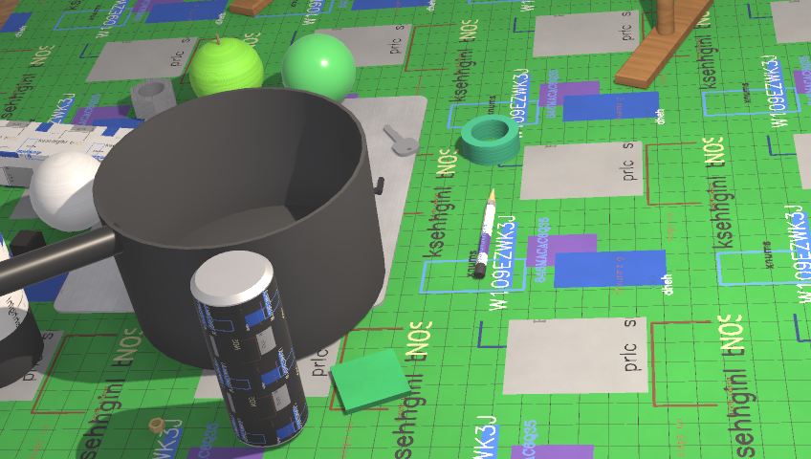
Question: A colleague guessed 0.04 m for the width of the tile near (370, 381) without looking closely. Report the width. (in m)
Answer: 0.047 m

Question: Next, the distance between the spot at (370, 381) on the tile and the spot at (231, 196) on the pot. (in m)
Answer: 0.243 m

